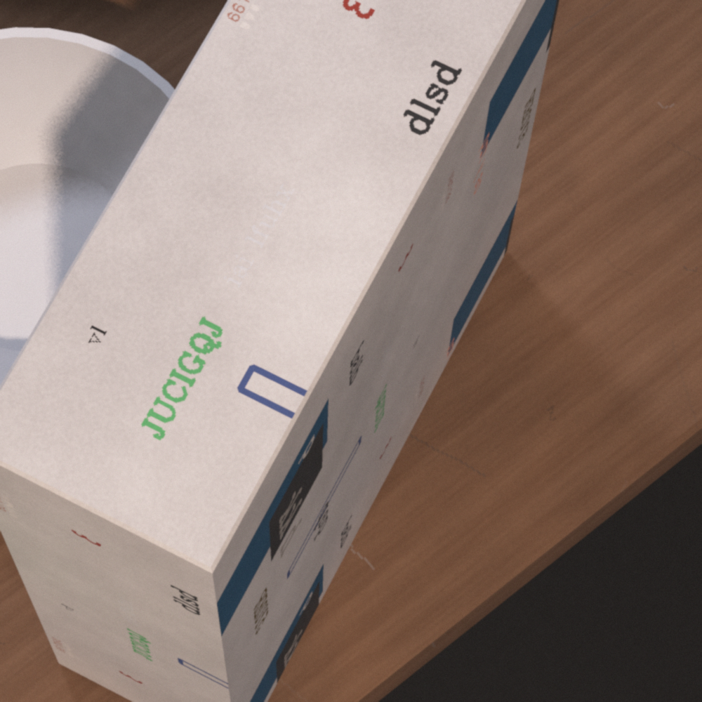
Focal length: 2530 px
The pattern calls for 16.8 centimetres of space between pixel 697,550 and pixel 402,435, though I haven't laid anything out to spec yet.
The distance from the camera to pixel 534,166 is 75.8 centimetres.
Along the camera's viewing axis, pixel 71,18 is 77.1 centimetres out.
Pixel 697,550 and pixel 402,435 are 95.9 centimetres apart.
